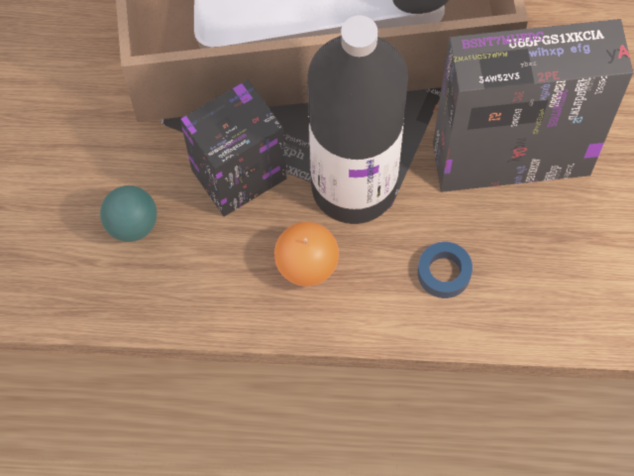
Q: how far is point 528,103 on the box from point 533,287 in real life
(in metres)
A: about 0.22 m
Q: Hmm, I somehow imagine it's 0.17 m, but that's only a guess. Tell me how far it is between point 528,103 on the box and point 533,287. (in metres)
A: about 0.22 m
